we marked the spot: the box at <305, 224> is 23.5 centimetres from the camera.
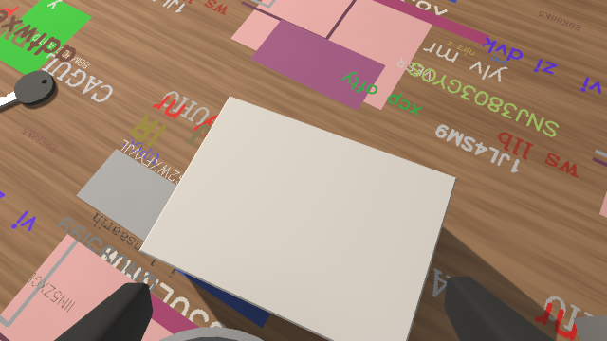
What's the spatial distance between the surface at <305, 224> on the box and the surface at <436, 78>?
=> ~22 centimetres
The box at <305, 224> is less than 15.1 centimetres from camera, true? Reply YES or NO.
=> NO
